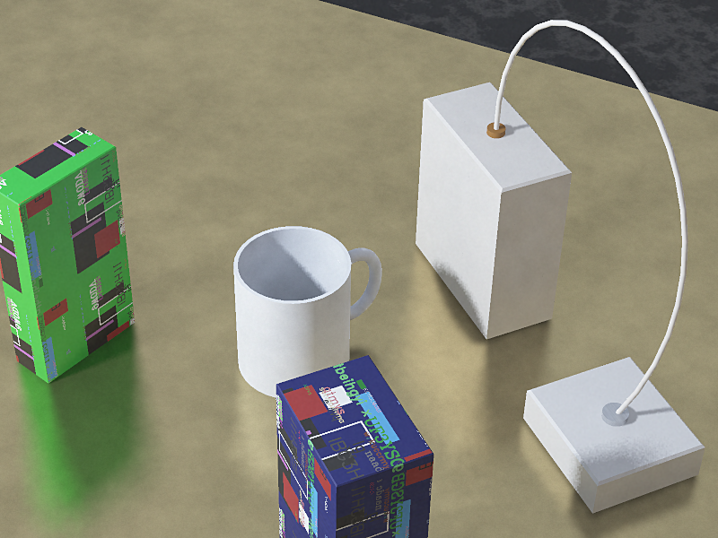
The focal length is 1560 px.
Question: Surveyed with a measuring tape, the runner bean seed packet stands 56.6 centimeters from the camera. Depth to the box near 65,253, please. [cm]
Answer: Somewhere near 114.5 cm.

